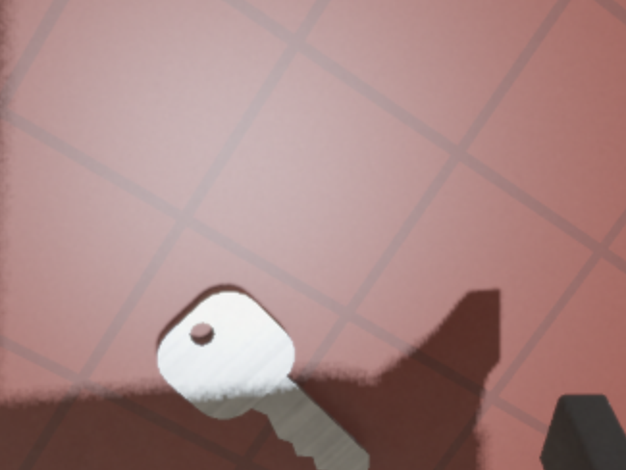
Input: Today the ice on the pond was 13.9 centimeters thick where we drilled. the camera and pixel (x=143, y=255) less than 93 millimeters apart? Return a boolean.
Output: False
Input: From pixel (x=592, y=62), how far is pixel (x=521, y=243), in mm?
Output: 30
